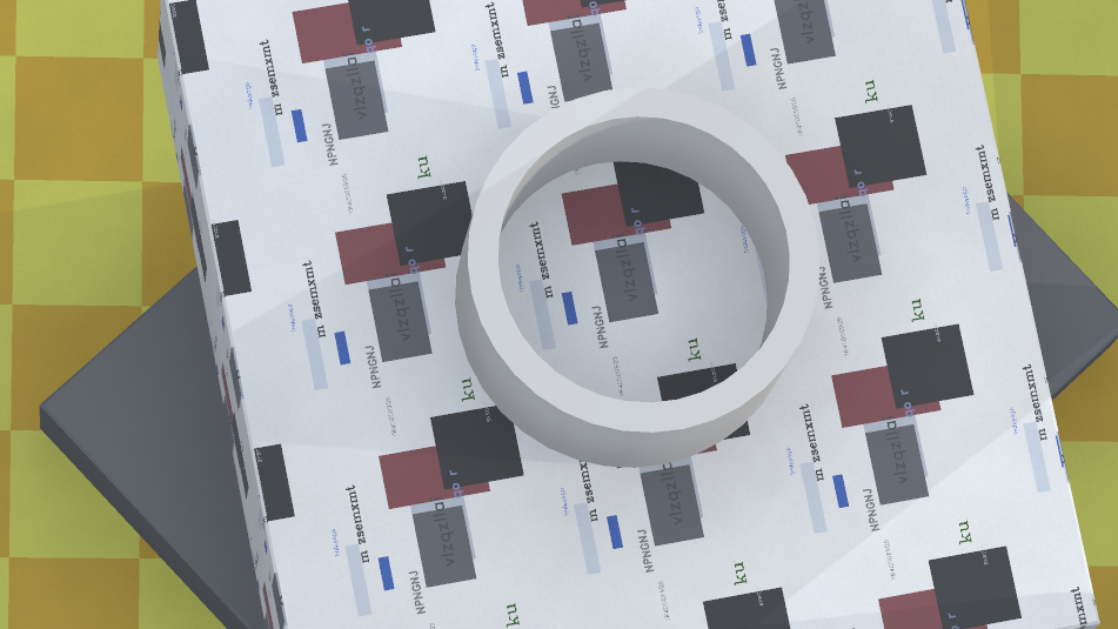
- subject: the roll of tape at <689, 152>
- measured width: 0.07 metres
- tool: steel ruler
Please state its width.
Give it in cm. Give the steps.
Real span = 7.0 cm (as stated)
No estimate is needed, so the answer is 7.0 cm.
